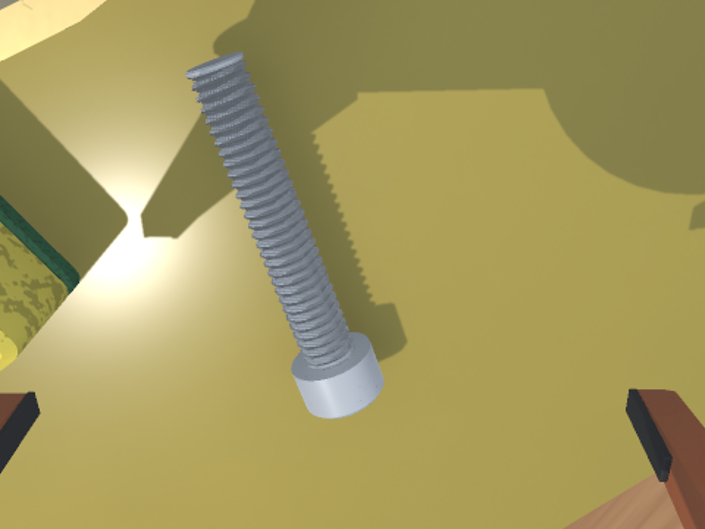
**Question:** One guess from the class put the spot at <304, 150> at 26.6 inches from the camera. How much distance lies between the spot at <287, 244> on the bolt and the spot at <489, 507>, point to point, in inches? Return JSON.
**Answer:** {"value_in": 3.7}

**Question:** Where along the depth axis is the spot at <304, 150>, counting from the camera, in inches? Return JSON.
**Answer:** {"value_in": 6}

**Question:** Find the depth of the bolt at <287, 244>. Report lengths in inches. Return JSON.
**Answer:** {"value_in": 5.8}

